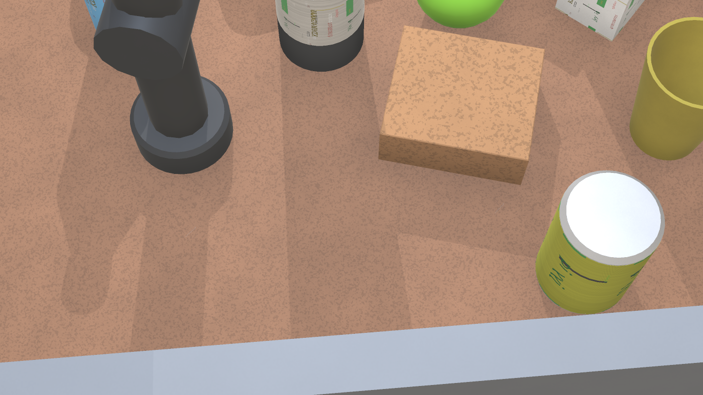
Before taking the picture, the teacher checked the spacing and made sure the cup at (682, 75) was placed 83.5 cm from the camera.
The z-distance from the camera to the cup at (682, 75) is 83.5 cm.
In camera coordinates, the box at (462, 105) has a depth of 81.6 cm.
